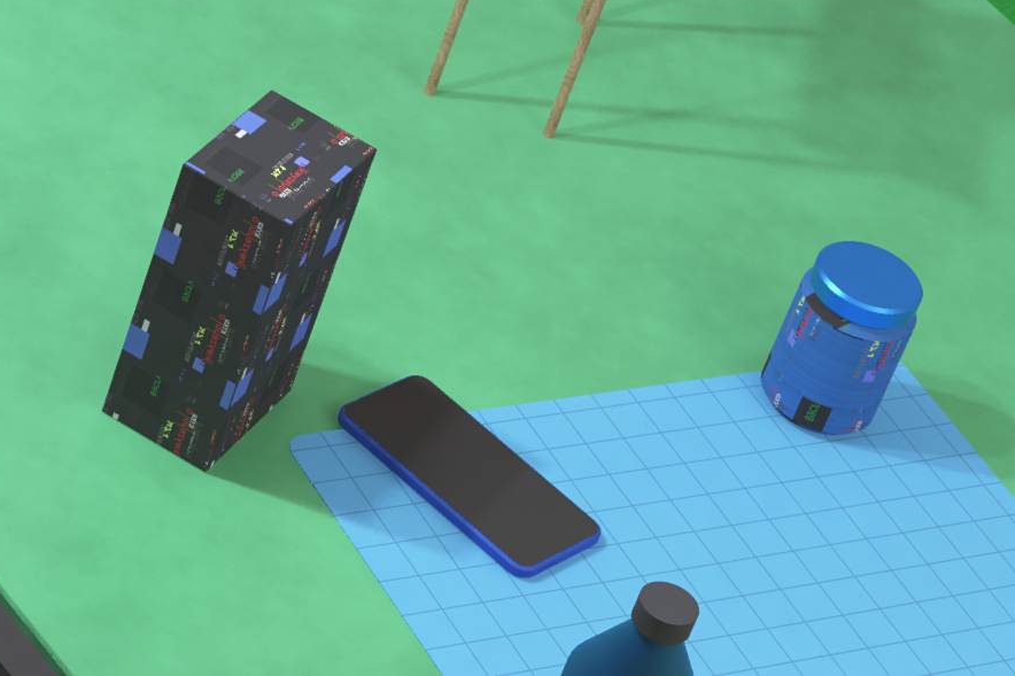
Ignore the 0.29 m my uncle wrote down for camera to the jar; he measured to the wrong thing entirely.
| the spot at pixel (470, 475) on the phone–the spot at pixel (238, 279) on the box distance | 0.2 m |
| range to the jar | 2.57 m |
